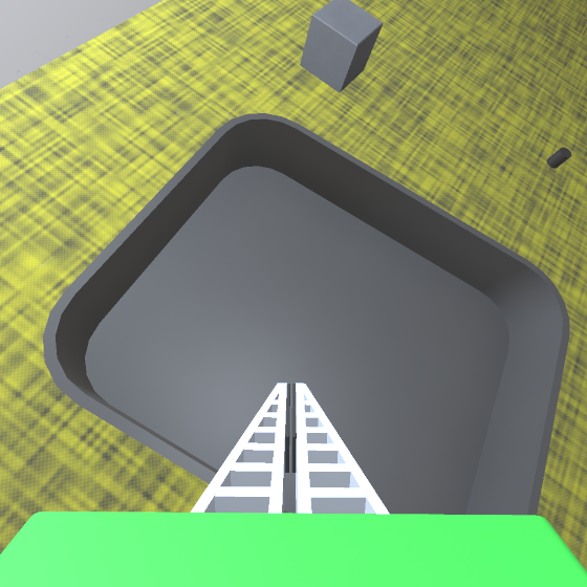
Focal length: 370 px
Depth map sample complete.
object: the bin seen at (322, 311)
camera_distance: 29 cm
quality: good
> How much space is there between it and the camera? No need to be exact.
29 cm
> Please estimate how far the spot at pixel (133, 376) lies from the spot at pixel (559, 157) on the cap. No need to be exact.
48 cm
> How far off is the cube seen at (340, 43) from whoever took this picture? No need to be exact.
35 cm
